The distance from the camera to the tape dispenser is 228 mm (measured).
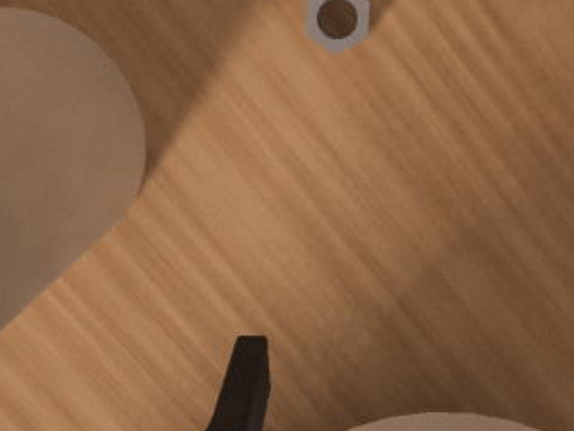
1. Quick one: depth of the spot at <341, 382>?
229 mm
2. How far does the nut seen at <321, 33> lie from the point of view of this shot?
188 mm
